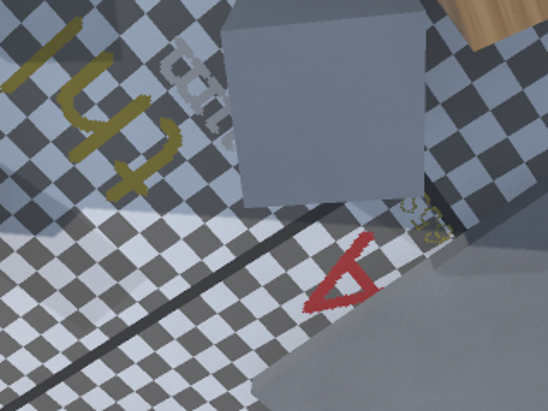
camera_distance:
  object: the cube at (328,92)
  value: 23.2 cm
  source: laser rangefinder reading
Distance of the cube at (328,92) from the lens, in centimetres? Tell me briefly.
23.2 cm.

